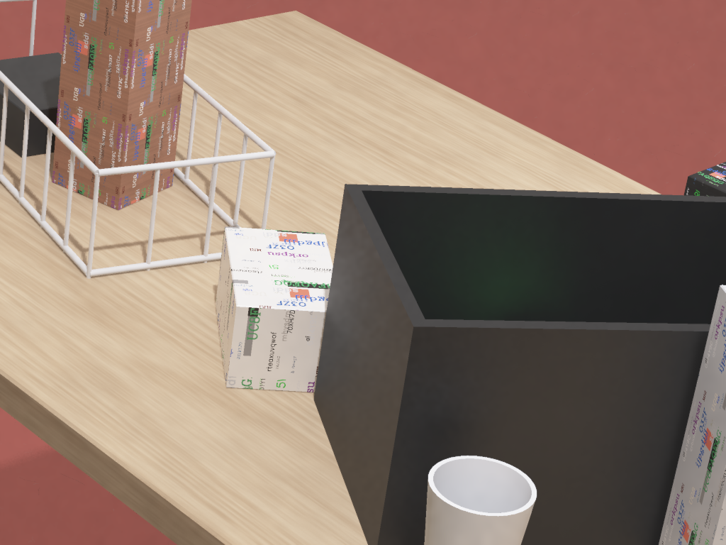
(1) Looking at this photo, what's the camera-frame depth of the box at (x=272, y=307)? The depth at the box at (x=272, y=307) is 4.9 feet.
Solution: 4.9 feet.
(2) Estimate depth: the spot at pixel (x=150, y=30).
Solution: Approximately 5.6 feet.
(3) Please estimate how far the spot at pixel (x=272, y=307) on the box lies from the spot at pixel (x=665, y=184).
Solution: Approximately 9.6 feet.
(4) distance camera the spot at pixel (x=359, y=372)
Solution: Approximately 4.6 feet.
